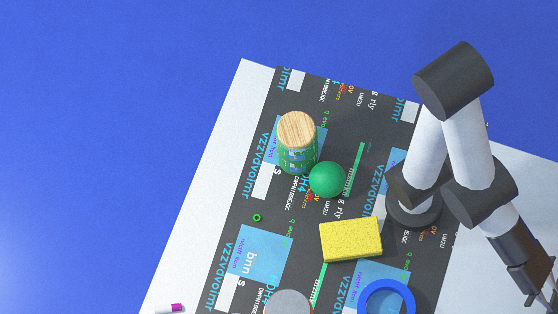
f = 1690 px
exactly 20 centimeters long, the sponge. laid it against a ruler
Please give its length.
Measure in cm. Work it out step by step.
Physical span = 20.0 cm, as given
Answer: 20.0 cm
